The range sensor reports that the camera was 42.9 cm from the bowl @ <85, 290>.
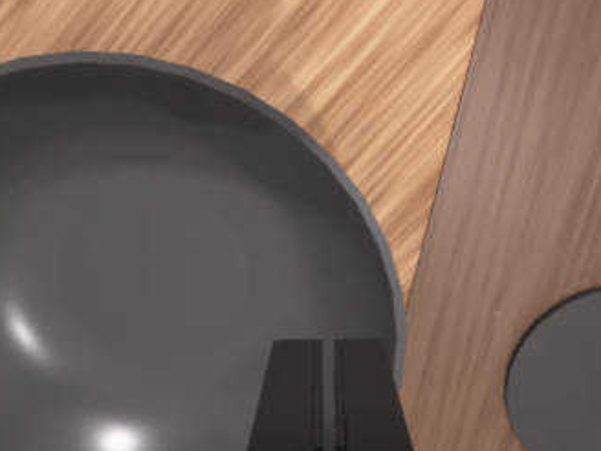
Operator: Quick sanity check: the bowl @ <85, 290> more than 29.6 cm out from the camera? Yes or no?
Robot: Yes.
